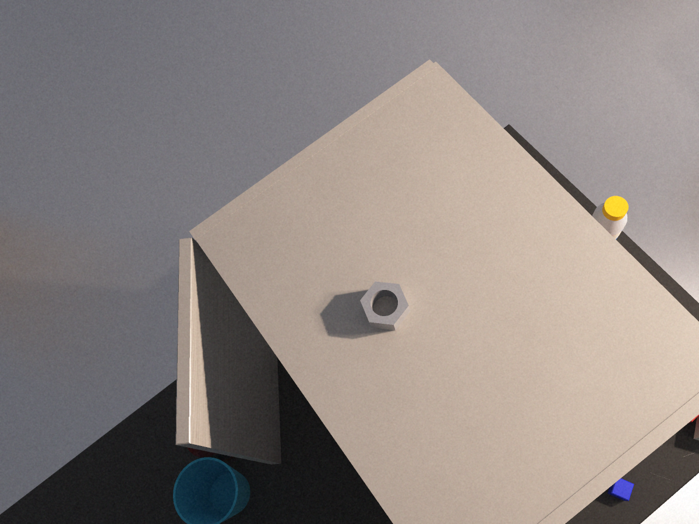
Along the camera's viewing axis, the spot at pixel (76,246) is 1878 mm out.
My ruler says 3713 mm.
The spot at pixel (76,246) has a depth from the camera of 3713 mm.
